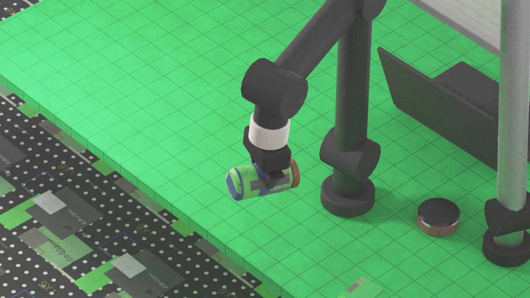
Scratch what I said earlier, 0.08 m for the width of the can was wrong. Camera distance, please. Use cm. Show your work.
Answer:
Actual size ≈ 8.5 cm
Edge pixels: (416, 217), (459, 217)
Size in the image = 459 - 416 = 43 px
Focal length ≈ 2270 px
Depth = focal length · actual size / size in the image = 2270 · 8.5 / 43 = 448.7 cm
